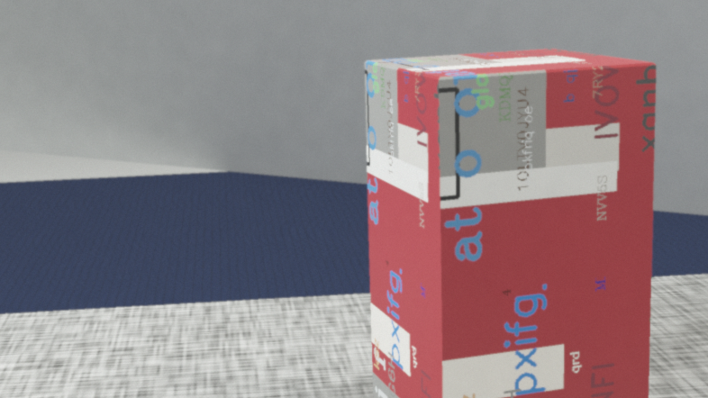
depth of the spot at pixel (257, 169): 499 centimeters
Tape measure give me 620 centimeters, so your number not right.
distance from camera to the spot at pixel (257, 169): 620 centimeters
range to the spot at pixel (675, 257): 433 centimeters
